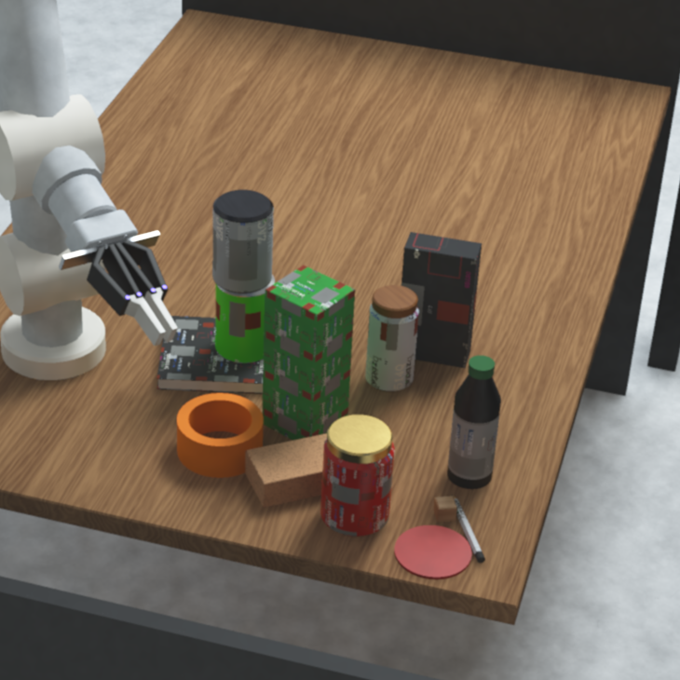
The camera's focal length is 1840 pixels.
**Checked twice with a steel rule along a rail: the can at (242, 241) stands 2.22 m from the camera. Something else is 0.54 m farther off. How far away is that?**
2.76 m

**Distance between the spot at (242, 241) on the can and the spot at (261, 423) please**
0.22 m

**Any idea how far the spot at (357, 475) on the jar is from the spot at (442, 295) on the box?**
0.37 m

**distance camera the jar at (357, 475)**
2.04 m

